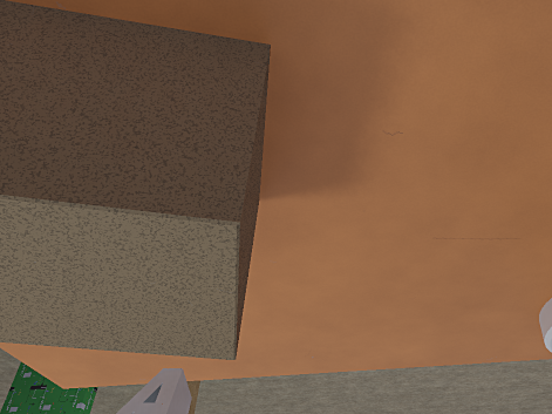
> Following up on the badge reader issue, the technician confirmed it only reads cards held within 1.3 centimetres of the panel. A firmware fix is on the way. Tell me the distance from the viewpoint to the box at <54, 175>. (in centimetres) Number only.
15.4
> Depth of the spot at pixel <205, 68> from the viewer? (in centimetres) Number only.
18.9
